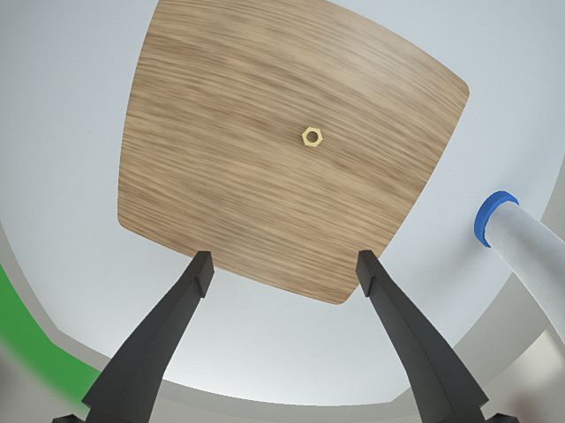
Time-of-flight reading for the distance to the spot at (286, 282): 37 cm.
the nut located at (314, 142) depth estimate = 26 cm
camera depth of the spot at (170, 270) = 38 cm
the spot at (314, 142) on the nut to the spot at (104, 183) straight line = 32 cm
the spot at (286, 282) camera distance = 37 cm
